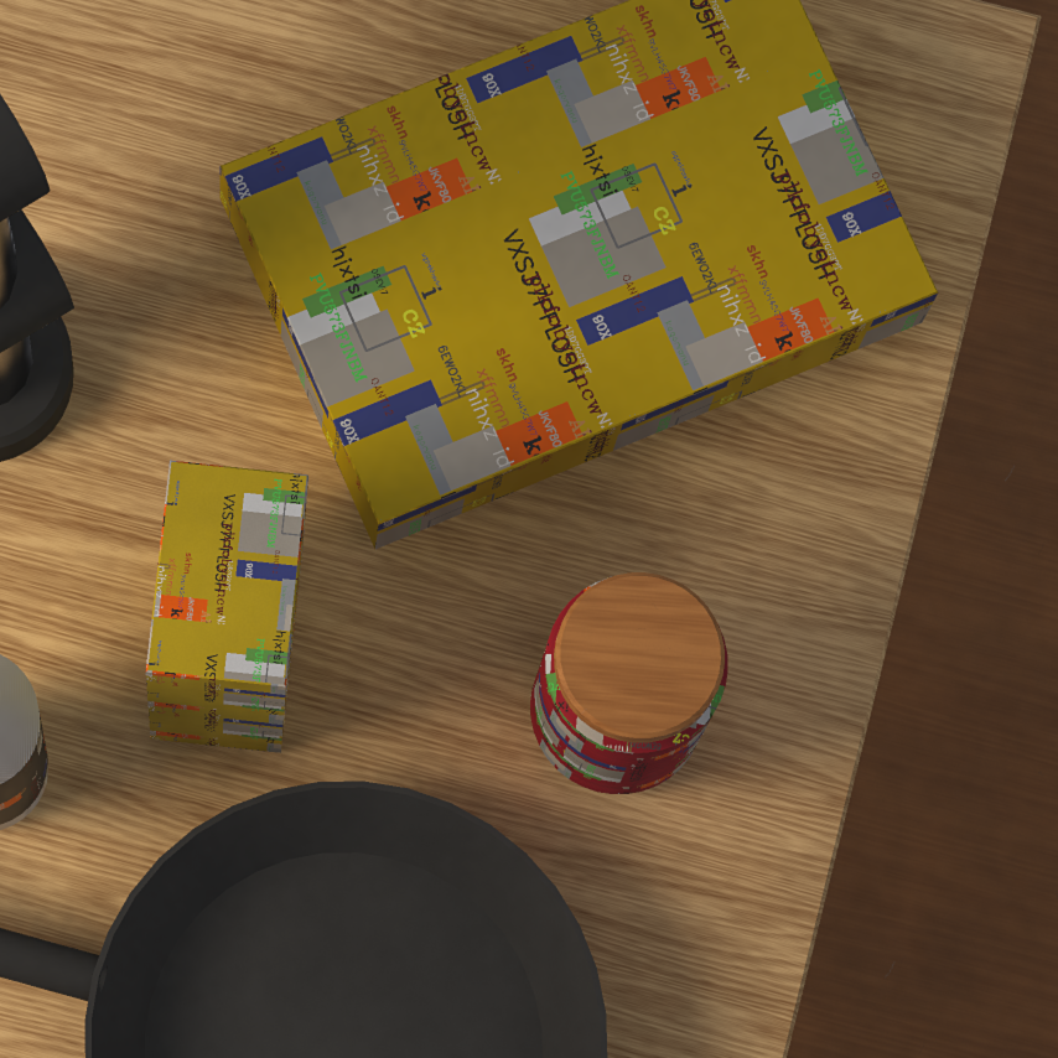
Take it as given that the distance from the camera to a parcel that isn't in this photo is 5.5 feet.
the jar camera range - 7 feet
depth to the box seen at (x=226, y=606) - 7 feet
